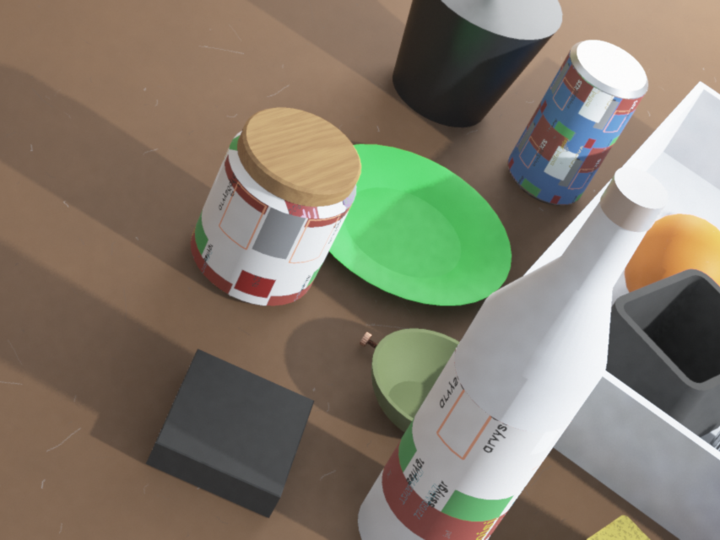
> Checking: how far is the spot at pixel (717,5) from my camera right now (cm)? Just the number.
168.7
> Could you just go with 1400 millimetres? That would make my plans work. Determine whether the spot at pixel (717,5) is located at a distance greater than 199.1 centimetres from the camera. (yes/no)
no
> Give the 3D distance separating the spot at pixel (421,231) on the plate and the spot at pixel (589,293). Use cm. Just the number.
38
